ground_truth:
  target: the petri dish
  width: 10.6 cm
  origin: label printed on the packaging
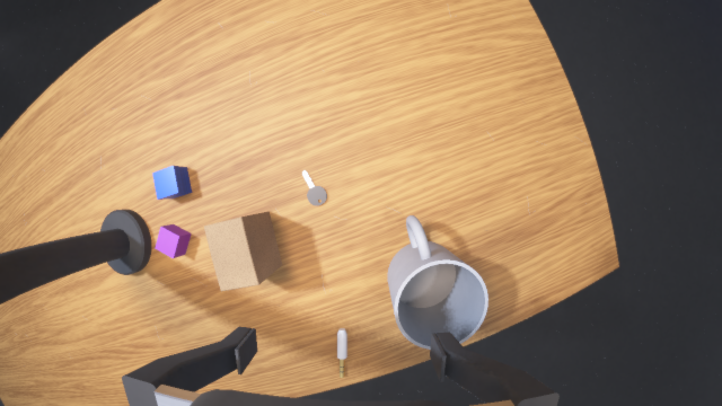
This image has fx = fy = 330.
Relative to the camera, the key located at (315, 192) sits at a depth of 36.8 cm.
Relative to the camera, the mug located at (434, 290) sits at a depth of 36.8 cm.
